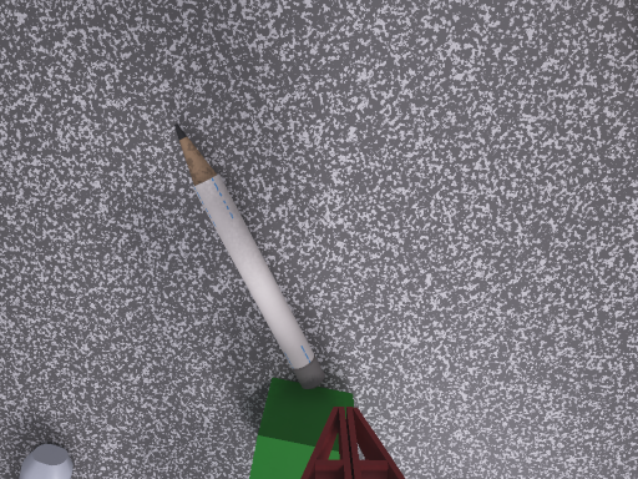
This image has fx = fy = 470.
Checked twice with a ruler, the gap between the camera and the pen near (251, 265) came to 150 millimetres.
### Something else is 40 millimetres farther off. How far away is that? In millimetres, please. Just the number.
190

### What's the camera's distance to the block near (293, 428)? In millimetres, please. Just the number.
150

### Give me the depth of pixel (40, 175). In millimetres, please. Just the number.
154

